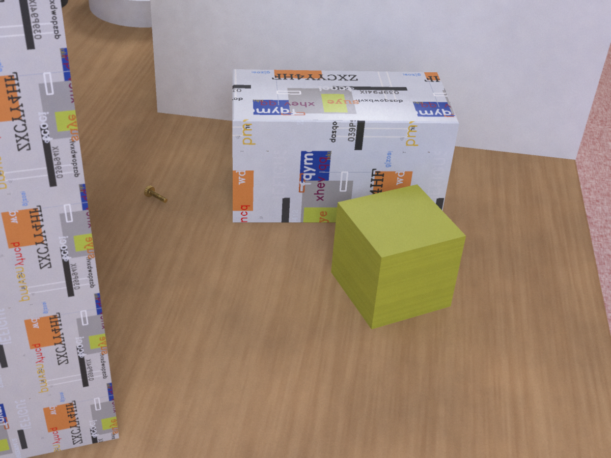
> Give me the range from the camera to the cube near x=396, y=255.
approximately 0.41m
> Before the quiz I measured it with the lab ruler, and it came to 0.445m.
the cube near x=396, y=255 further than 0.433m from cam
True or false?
true
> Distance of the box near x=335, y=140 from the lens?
approximately 0.511m
